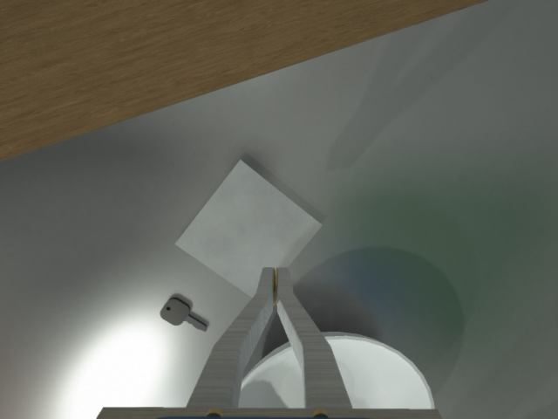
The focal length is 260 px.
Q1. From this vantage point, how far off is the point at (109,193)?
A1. 9 inches.

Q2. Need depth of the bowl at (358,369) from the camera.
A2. 10.9 inches.

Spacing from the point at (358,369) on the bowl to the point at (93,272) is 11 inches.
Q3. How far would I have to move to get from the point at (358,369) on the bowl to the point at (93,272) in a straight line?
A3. 11 inches.

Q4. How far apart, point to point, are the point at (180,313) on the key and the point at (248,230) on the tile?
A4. 4.1 inches.

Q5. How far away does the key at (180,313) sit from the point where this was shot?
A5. 9.9 inches.

